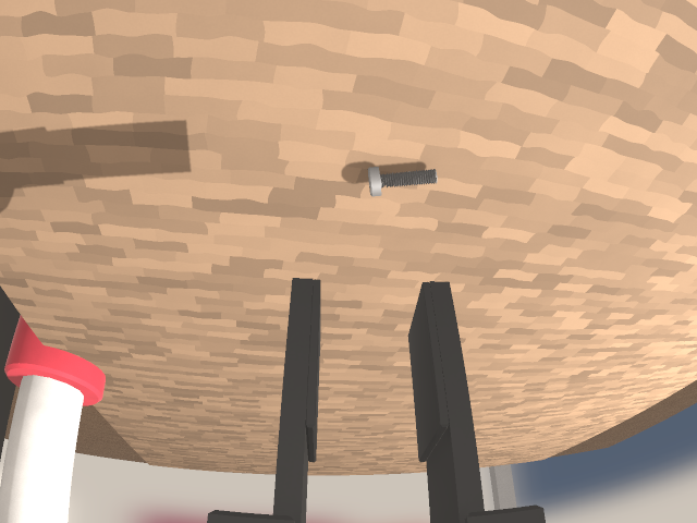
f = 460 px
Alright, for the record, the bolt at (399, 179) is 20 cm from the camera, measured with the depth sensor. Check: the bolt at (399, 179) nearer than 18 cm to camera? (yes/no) No.
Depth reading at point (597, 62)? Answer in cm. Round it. 16 cm.
